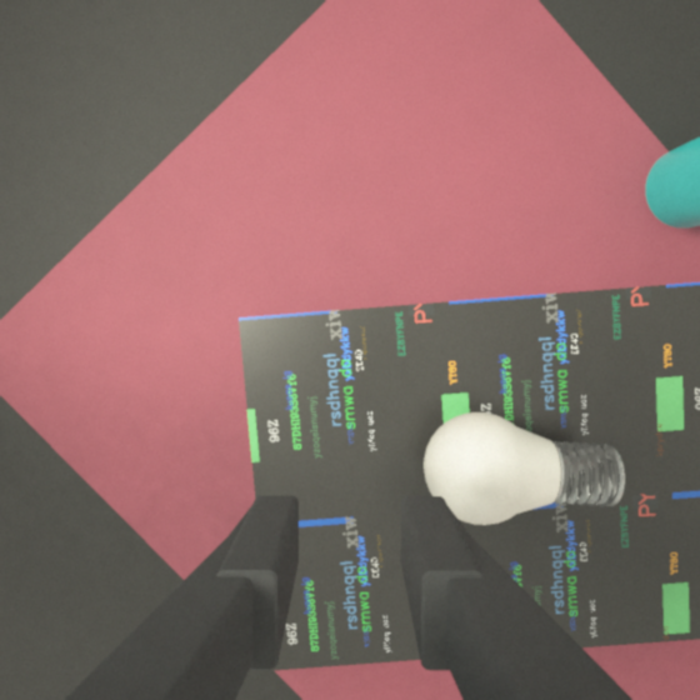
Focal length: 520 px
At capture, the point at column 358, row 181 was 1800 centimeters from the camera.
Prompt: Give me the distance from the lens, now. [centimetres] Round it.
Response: That 1800 centimeters doesn't fit this picture. I'd estimate 26 centimeters.

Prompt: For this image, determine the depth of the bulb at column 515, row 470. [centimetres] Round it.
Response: Roughly 20 centimeters.

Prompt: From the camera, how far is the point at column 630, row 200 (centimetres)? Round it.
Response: Roughly 26 centimeters.

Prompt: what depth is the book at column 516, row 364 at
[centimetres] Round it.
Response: Roughly 24 centimeters.

